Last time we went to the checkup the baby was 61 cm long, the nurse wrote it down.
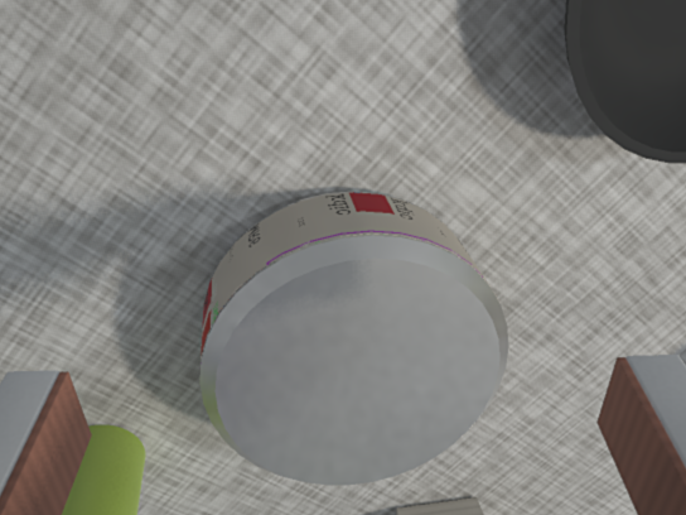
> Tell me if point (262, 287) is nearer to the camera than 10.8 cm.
Nope.
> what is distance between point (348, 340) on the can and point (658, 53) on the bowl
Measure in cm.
Estimated: 11.2 cm.
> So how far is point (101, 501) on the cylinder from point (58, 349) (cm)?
I get 4.6 cm.
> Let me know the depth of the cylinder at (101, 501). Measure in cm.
18.3 cm.
